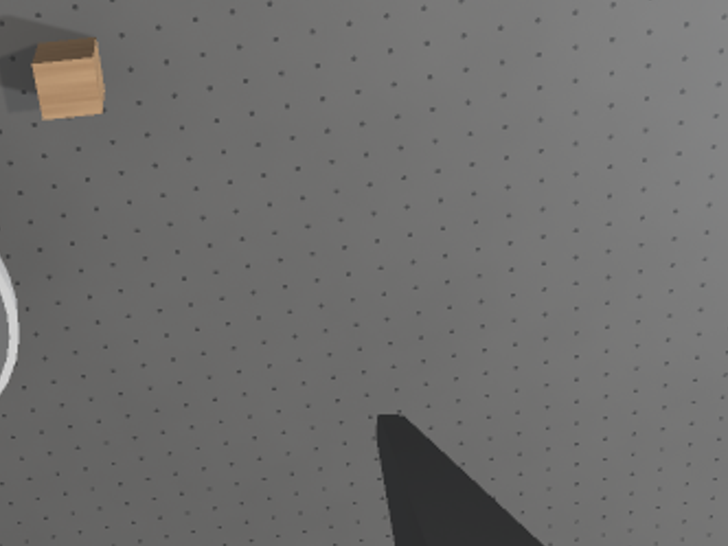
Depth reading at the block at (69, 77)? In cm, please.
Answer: 26.9
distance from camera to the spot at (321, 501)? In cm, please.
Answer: 41.7
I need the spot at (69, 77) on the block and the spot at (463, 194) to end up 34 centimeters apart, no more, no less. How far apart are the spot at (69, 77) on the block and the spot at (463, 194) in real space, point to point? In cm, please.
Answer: 14.7
